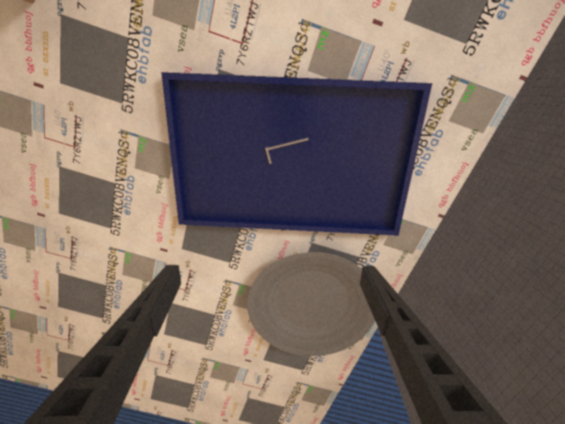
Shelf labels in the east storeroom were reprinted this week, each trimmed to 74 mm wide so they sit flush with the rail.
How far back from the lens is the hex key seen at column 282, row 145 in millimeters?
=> 343
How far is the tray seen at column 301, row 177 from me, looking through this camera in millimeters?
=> 361
